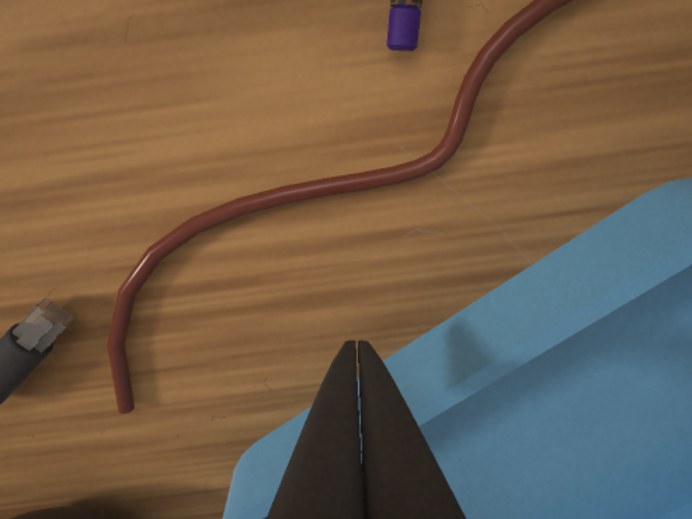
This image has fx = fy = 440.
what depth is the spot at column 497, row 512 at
20.6 cm
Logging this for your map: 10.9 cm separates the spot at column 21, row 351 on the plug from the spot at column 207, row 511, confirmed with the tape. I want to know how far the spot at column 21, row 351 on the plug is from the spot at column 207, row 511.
10.9 cm
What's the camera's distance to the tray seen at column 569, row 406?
18.4 cm
